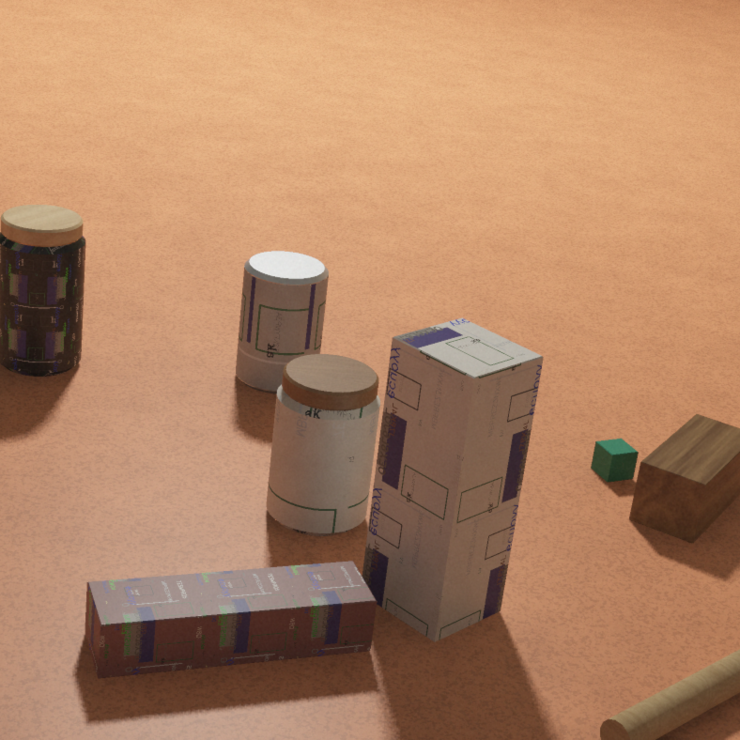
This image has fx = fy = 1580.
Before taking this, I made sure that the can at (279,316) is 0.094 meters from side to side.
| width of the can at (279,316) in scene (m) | 0.094 |
